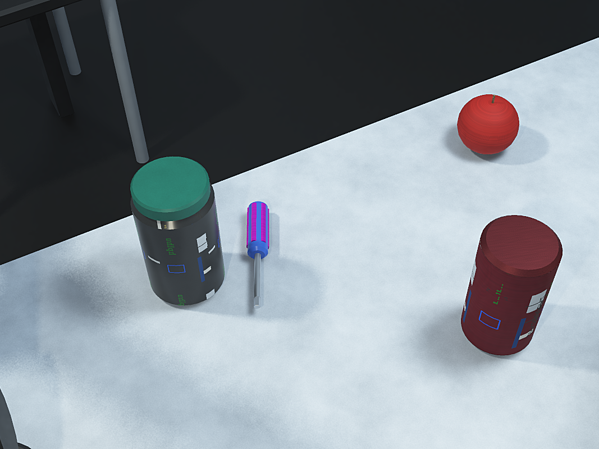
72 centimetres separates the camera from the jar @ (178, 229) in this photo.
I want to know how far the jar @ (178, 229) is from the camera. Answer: 72 centimetres
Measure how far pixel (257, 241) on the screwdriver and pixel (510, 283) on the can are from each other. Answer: 27.7 centimetres
